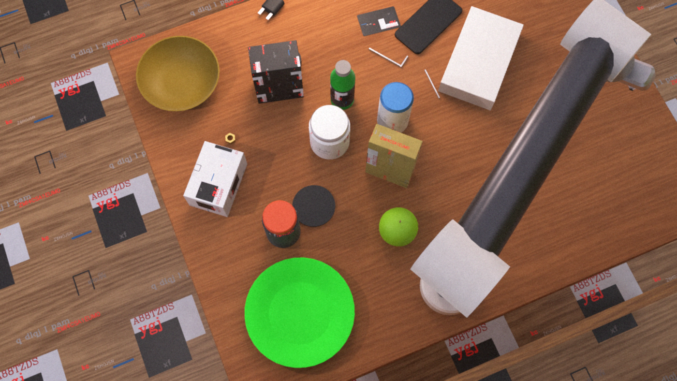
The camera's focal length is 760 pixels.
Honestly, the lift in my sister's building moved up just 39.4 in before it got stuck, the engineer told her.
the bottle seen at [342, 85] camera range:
58.7 in
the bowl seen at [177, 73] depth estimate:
63.7 in
